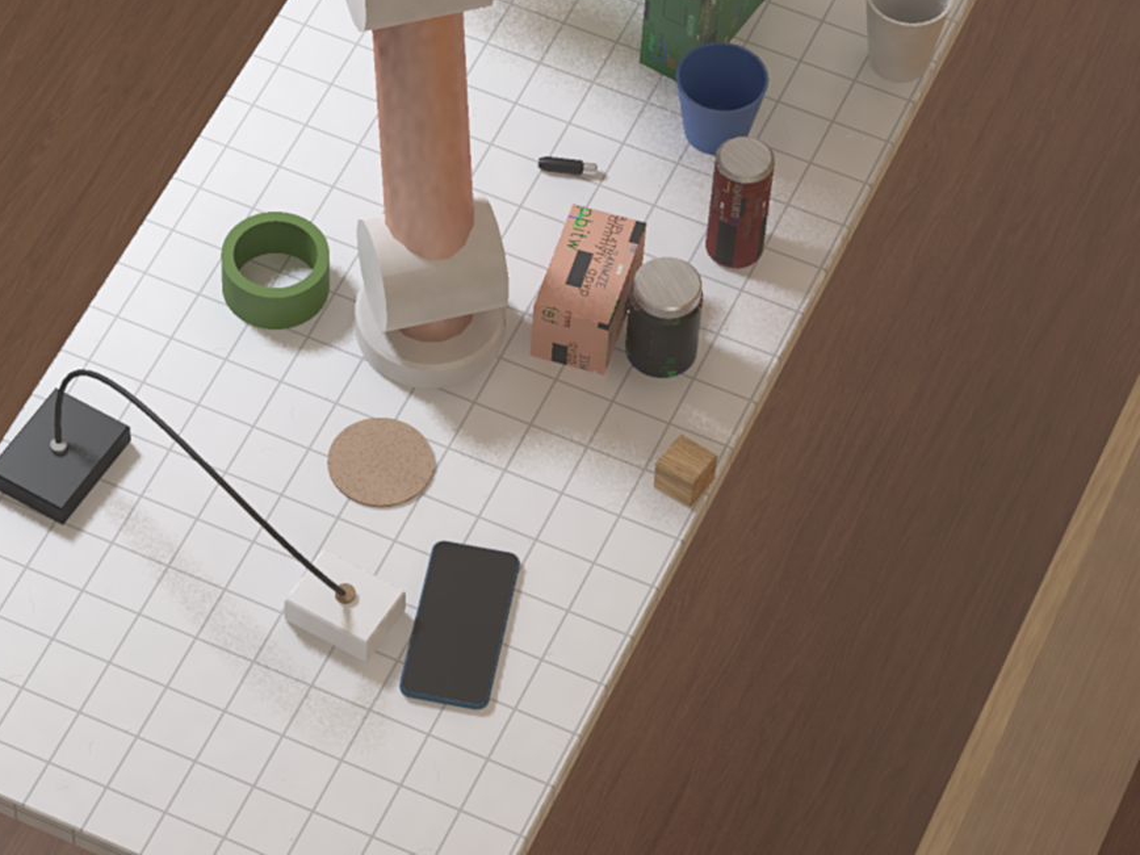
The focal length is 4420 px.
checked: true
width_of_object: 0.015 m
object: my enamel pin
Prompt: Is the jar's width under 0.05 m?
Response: No.

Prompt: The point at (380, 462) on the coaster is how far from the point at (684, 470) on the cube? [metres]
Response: 0.27 m.

